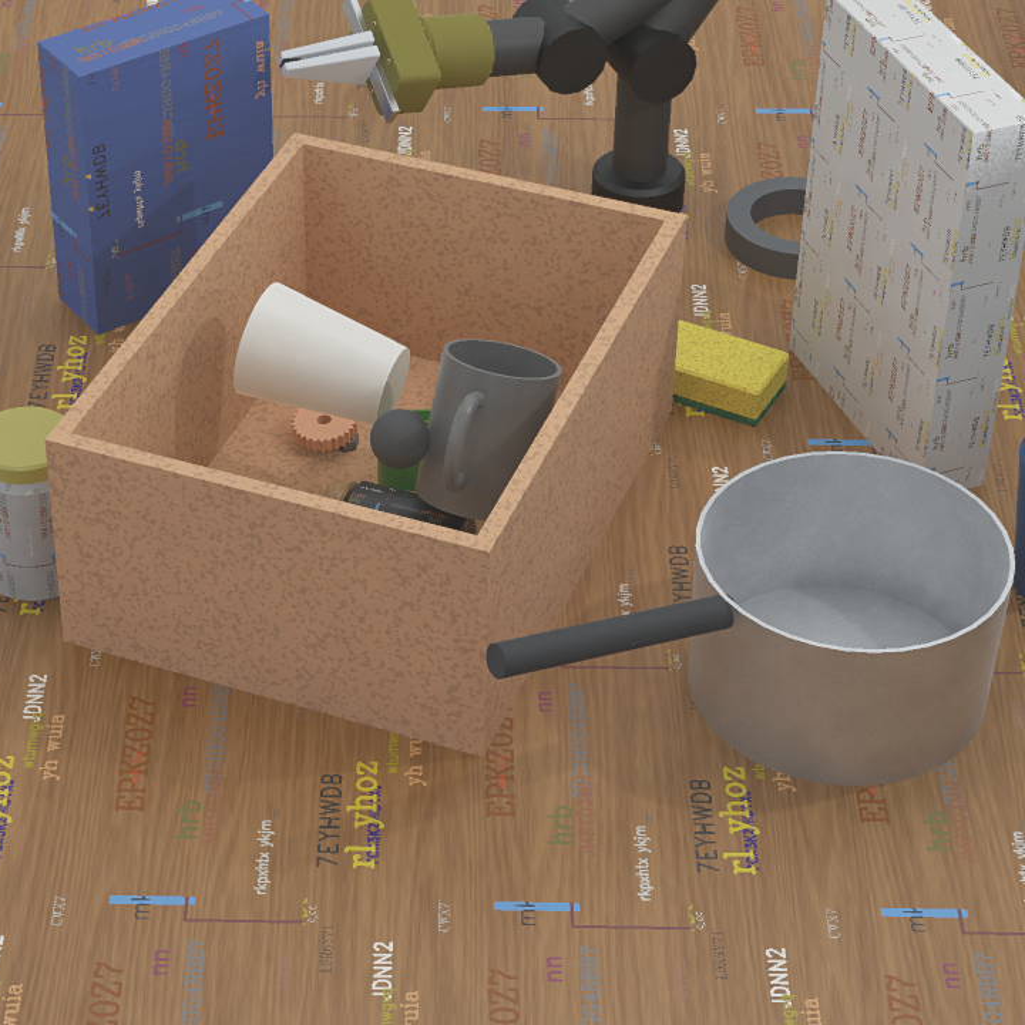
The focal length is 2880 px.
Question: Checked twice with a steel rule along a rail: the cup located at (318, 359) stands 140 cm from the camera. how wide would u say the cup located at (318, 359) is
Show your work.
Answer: Depth = 140.0 cm (from the question)
Edge pixels: (299, 408), (345, 316)
Span in pixels = sqrt((345 - 299)^2 + (408 - 316)^2) = 103 px
Actual span = depth * span in pixels / focal length = 140.0 * 103 / 2880 = 5.0 cm
